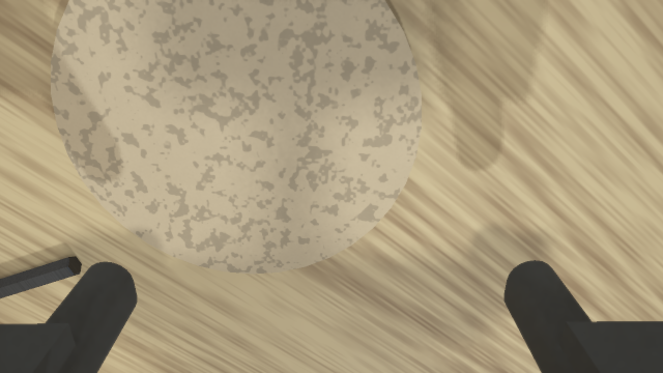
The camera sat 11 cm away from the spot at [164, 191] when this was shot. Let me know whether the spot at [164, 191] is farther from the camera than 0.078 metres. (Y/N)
Y

